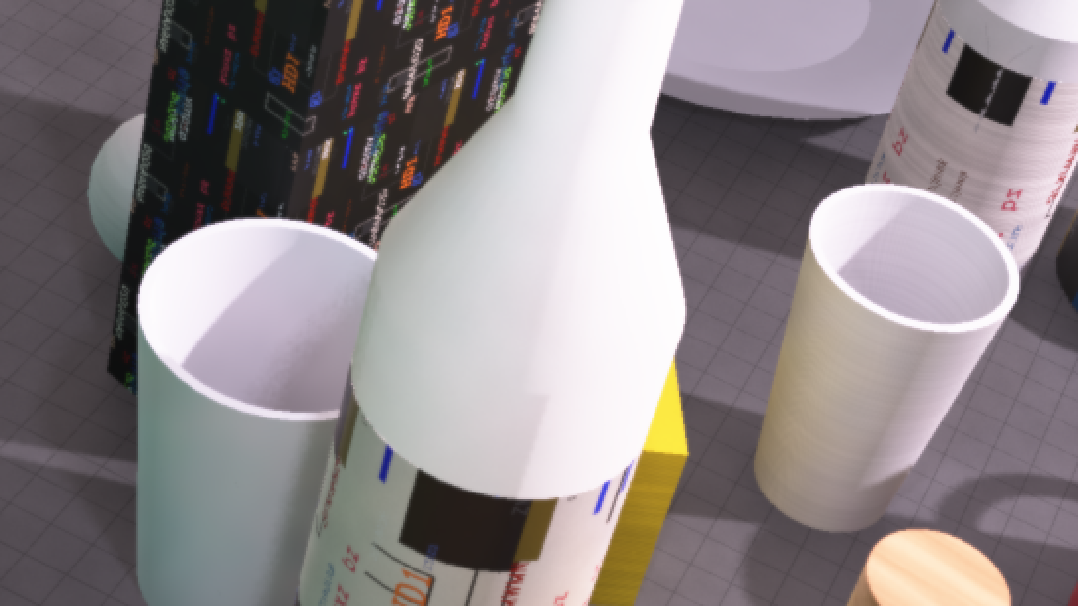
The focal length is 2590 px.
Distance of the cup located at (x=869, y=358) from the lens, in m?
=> 0.79m from the camera.
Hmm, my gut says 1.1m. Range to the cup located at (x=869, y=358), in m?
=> About 0.79m from the camera.
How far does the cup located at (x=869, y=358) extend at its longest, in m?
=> It's 0.11m long.
